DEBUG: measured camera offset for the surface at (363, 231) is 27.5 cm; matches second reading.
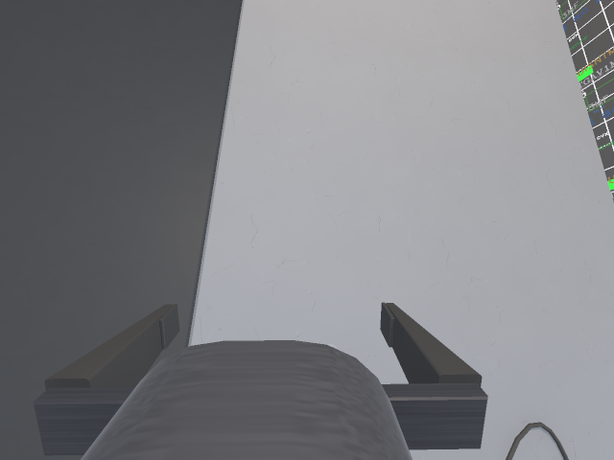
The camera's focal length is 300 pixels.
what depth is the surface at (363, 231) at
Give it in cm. 27.5 centimetres
